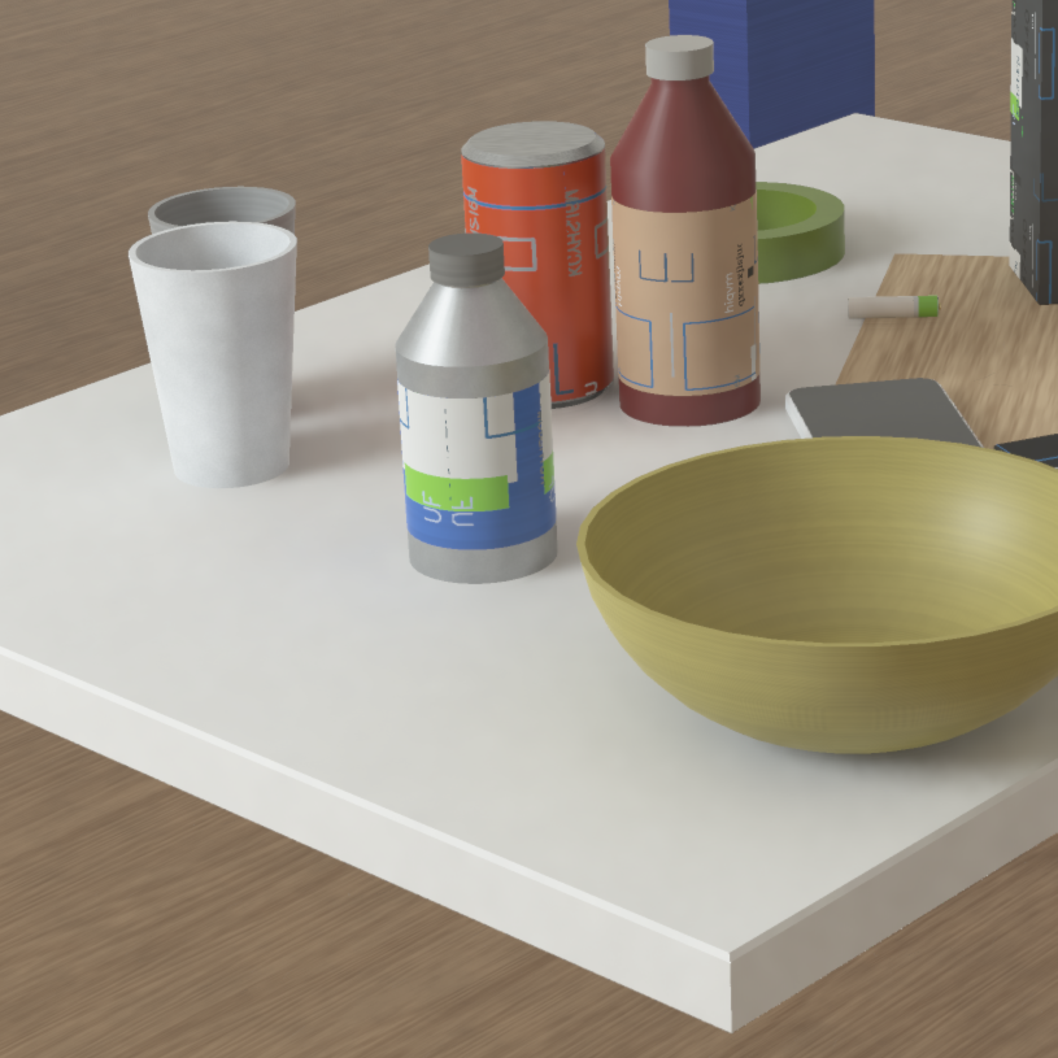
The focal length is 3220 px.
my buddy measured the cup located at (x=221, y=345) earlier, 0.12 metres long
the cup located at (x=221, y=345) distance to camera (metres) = 1.39
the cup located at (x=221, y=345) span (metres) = 0.12
